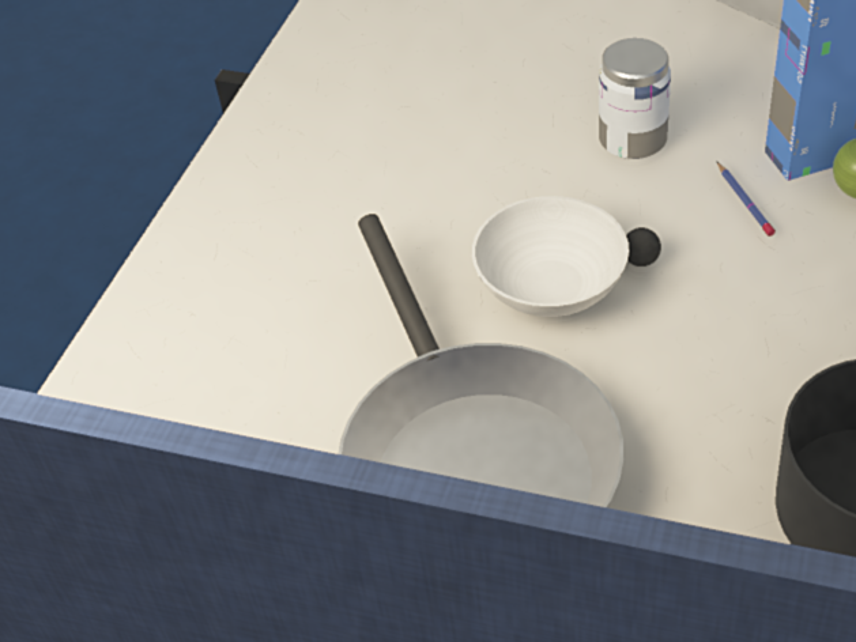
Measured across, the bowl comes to 0.15 metres.
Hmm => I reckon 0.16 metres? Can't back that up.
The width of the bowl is 0.15 metres.
